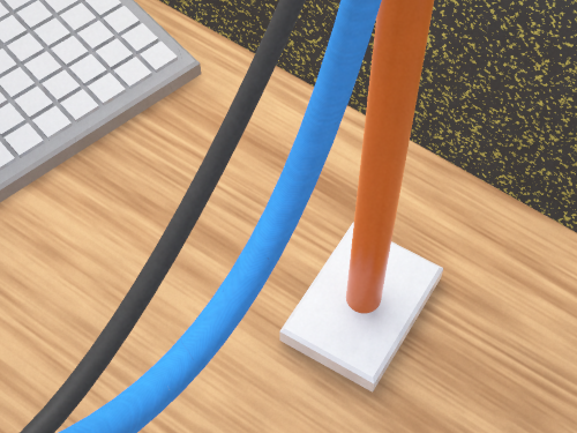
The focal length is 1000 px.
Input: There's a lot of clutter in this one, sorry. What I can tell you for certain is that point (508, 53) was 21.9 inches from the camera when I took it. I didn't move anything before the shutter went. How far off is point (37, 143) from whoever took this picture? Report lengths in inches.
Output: about 16.4 inches
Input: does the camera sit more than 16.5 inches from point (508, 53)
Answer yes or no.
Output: yes
